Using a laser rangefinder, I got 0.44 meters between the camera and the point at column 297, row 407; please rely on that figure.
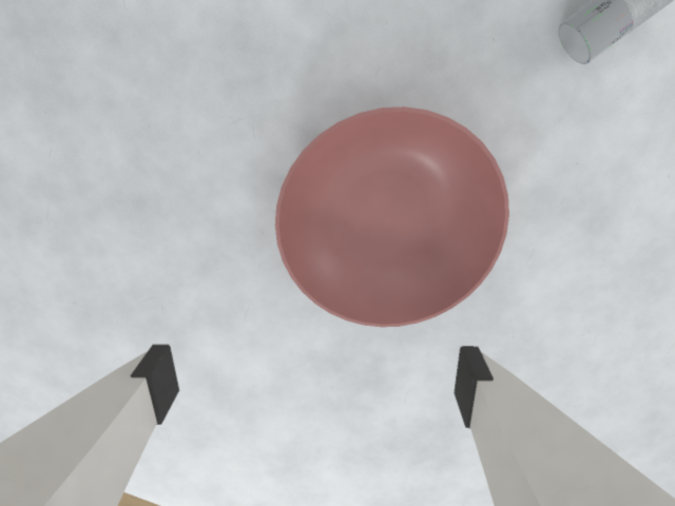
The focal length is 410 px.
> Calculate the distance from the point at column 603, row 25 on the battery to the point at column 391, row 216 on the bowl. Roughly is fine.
About 0.19 meters.
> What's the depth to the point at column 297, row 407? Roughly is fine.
0.44 meters.
